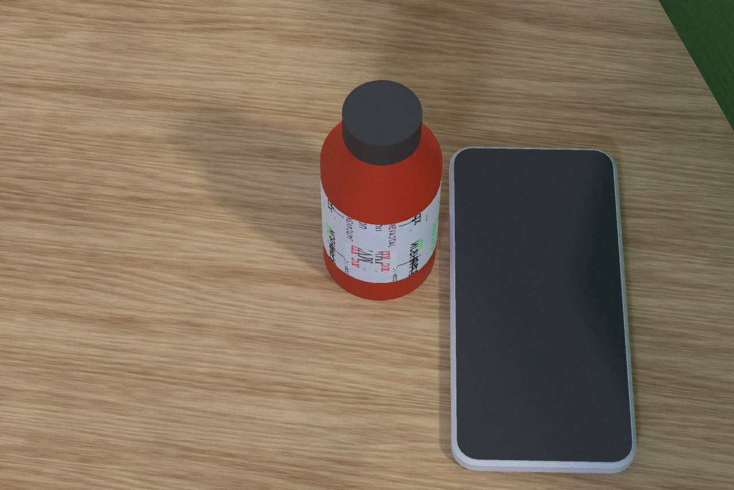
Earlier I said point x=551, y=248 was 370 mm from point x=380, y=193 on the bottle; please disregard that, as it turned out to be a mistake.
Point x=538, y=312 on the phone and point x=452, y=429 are 63 mm apart.
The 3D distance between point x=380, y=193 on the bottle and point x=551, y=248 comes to 101 mm.
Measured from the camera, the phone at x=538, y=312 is 676 mm away.
